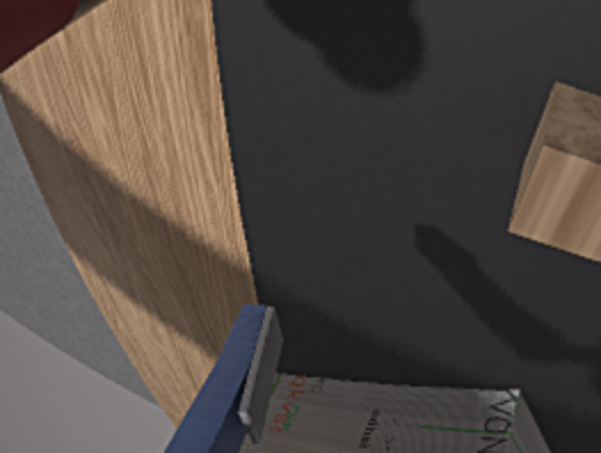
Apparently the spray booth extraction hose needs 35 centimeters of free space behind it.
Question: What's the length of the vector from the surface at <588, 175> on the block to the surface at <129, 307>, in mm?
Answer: Around 358 mm

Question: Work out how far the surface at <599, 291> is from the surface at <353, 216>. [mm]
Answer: Around 98 mm

